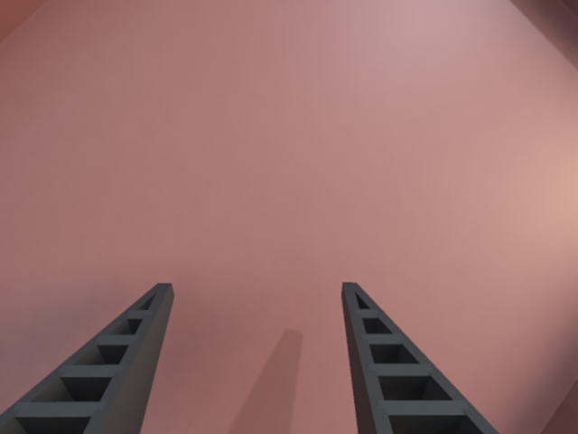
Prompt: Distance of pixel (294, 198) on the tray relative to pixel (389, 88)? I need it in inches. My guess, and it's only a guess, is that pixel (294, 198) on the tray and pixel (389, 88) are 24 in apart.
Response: Approximately 2.3 in

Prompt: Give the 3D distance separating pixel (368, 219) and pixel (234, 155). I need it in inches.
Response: Approximately 2.3 in

